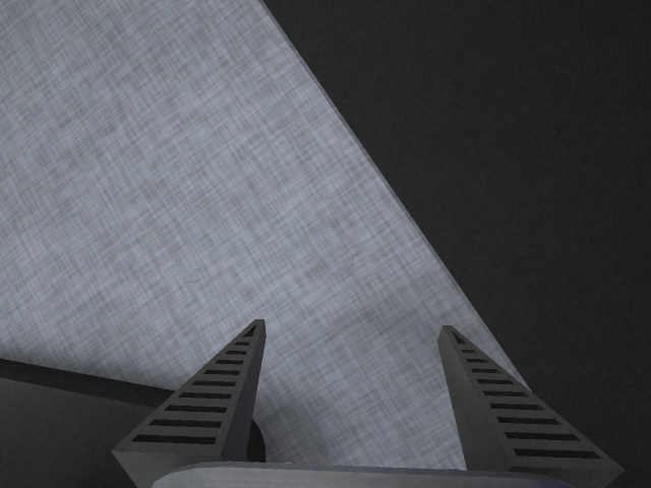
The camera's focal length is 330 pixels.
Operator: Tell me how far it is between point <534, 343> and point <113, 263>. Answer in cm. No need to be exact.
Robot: ~82cm
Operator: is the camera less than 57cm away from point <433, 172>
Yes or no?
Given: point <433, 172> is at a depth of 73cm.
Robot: no
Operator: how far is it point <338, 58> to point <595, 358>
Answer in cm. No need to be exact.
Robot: ~86cm
